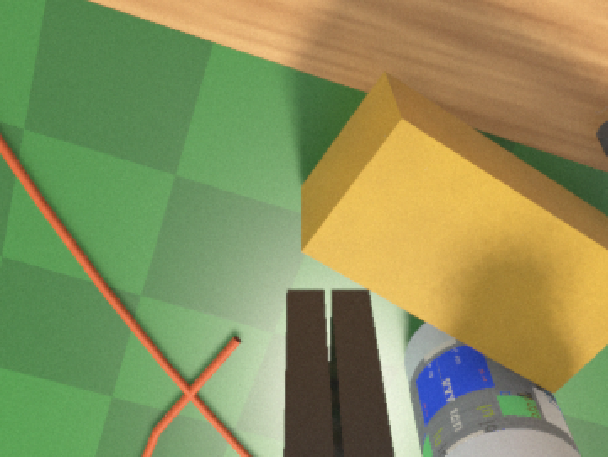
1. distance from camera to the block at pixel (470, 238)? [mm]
191 mm
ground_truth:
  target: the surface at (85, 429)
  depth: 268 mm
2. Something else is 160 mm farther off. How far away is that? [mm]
428 mm
